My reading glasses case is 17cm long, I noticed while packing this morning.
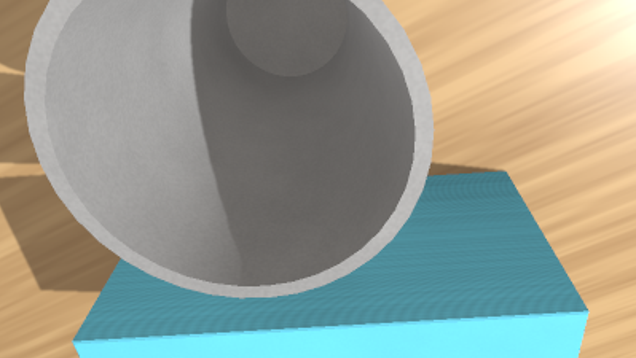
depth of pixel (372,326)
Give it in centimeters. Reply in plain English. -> It's about 13.6 cm away.
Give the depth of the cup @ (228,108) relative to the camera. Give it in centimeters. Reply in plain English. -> 15.3 cm.
